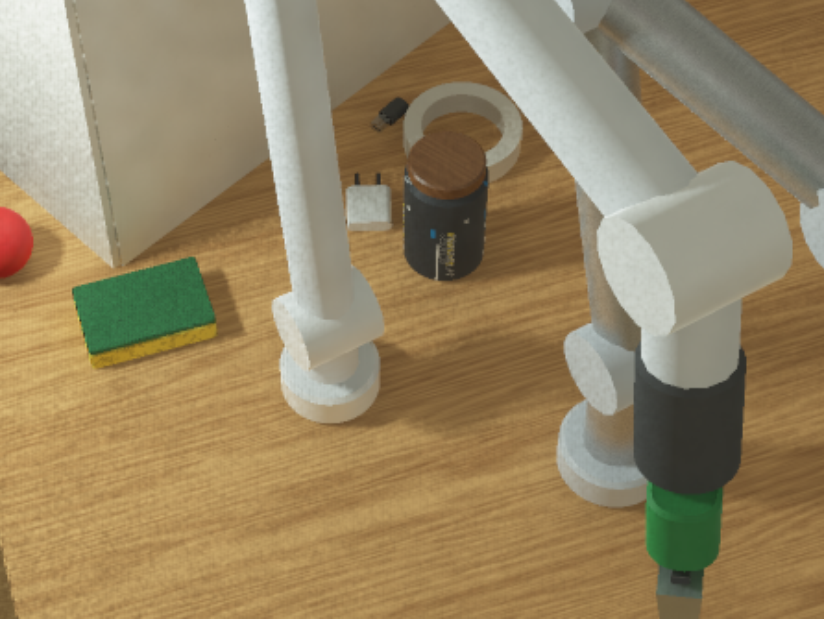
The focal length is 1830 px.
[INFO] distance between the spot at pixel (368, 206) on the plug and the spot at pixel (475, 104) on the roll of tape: 0.16 metres
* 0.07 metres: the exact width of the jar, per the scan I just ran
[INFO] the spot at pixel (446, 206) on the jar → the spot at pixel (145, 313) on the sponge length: 0.28 metres
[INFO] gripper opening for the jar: 0.07 metres
